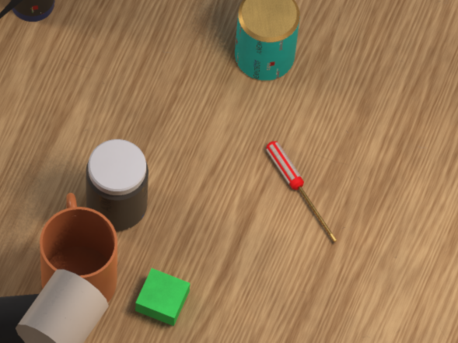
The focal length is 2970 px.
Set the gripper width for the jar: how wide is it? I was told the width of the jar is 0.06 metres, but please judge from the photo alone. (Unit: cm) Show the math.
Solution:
Depth ≈ 346.8 cm
Edge pixels: (86, 185), (147, 185)
Apparent size = 147 - 86 = 61 px
Actual size = depth · apparent size / focal length = 346.8 · 61 / 2970 = 7.1 cm
